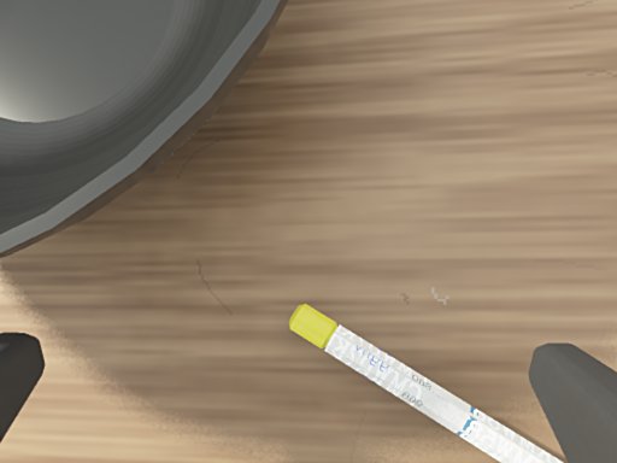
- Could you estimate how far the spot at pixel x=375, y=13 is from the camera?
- about 142 mm
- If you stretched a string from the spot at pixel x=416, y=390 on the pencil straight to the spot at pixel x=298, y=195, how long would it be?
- about 59 mm
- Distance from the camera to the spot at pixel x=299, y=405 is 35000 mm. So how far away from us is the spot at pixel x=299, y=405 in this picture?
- Roughly 125 mm. The 35000 mm figure must have the wrong number or unit.
